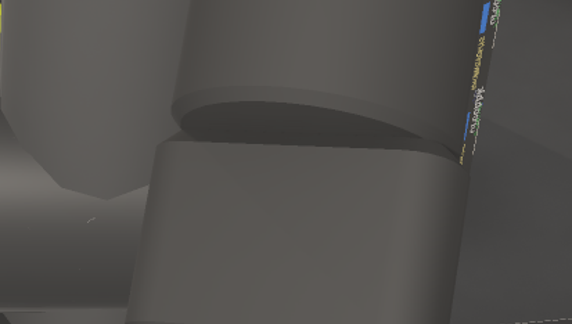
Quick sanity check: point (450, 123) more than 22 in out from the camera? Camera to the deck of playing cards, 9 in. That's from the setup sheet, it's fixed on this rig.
yes

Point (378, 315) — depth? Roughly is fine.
In camera coordinates, point (378, 315) has a depth of 25 in.

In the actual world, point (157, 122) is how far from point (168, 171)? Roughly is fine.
A string stretched from point (157, 122) to point (168, 171) would measure 14 in.

